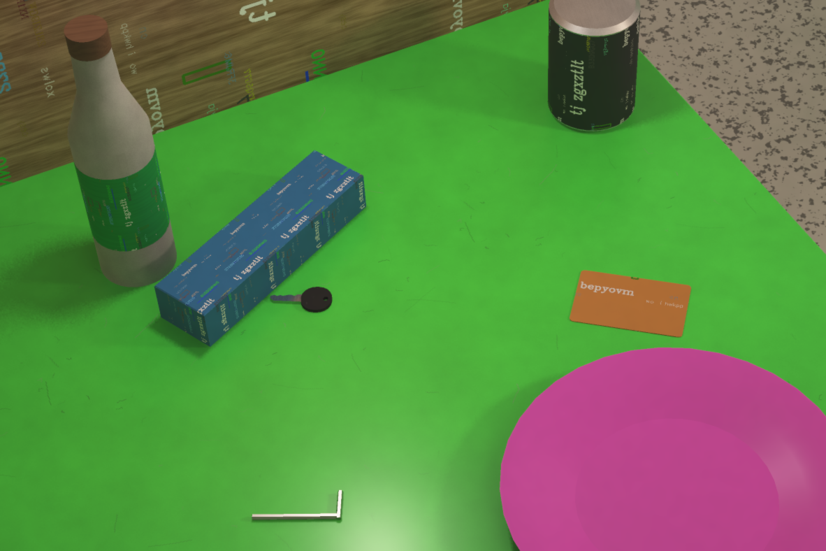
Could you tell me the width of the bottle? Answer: 0.06 meters or so.
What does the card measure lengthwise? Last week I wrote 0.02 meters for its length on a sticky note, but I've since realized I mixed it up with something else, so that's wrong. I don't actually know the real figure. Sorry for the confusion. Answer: It comes to about 0.09 meters.
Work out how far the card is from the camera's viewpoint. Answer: 1.36 meters or so.
